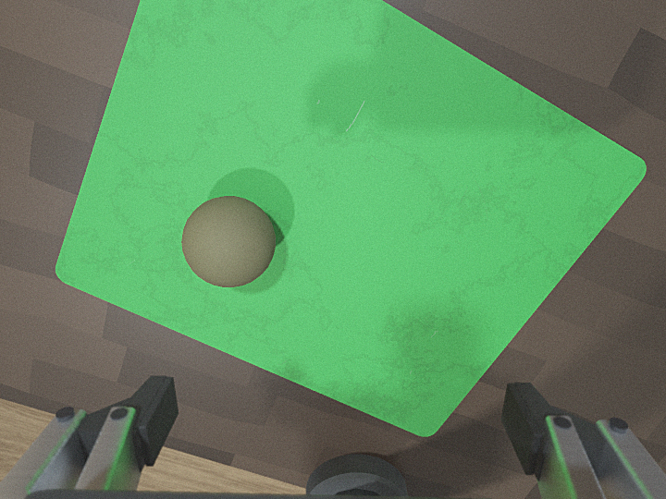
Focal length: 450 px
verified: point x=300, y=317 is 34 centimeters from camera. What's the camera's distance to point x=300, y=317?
Depth: 34 centimeters.
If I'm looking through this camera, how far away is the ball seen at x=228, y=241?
25.8 centimeters.
